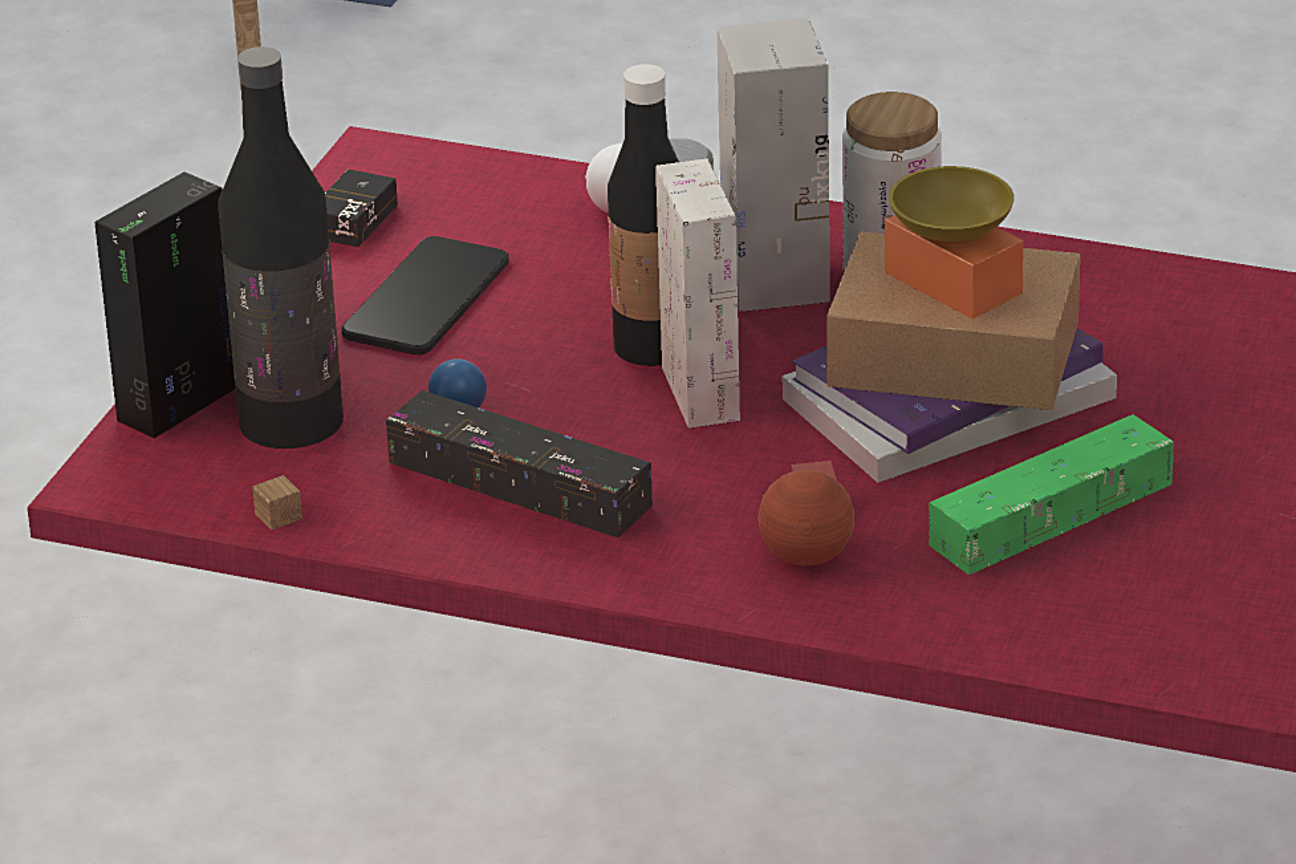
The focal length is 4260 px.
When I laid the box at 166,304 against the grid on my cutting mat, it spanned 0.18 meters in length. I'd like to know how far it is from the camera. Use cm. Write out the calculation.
Real span = 18.0 cm (given)
Edges: (157, 188), (173, 426)
Span in the image = sqrt((173 - 157)^2 + (426 - 188)^2) = 239 px
Distance from the camera = focal length * real span / span in the image = 4260 * 18.0 / 239 = 320.8 cm
